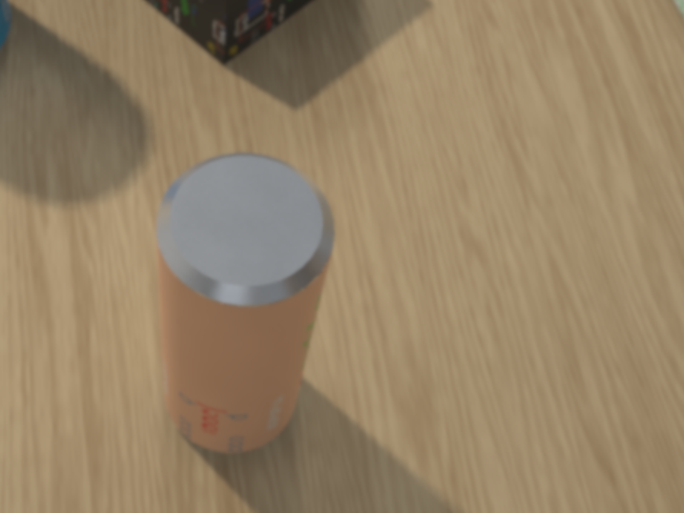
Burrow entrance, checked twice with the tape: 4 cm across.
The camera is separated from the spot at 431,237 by 47 cm.
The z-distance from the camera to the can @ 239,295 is 30 cm.
